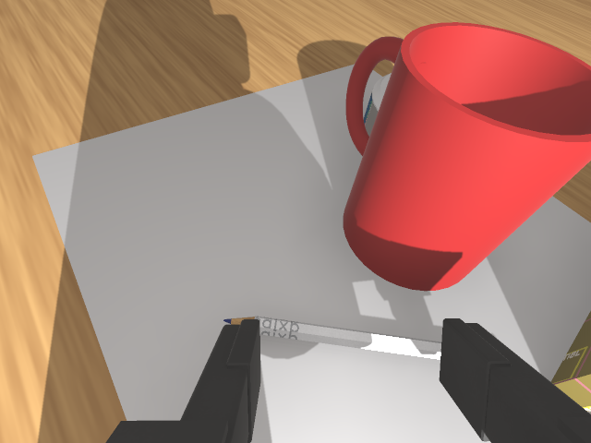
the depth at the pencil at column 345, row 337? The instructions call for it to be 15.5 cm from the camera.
~14 cm
